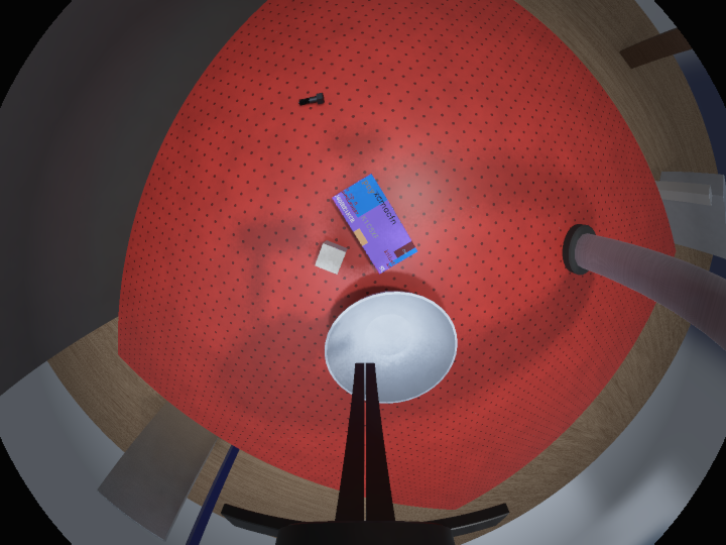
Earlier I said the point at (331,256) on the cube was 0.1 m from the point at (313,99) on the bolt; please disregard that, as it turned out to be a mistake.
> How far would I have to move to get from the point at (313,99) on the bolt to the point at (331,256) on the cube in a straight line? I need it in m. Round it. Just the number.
0.22
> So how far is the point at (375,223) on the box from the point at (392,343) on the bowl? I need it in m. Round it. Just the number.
0.18
